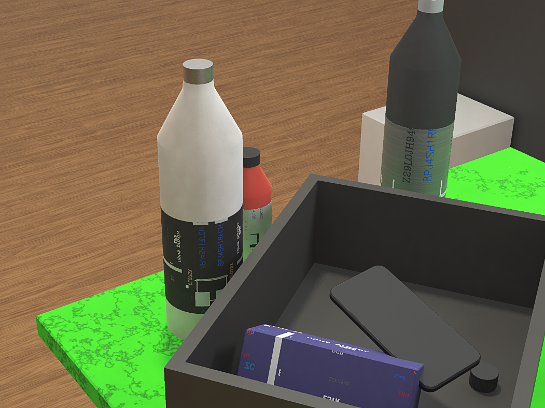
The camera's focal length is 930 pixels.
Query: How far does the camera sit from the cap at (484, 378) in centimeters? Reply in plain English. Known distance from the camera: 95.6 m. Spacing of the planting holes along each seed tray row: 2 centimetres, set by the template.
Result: Roughly 95.6 centimetres. The 95.6 m figure must have the wrong number or unit.
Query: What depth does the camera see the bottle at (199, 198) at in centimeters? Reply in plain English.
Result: The bottle at (199, 198) sits about 94.3 centimetres away.
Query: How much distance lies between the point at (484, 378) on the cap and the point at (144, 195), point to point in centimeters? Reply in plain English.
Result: approx 177.8 centimetres
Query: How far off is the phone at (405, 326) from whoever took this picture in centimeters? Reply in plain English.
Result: Close to 90.6 centimetres.
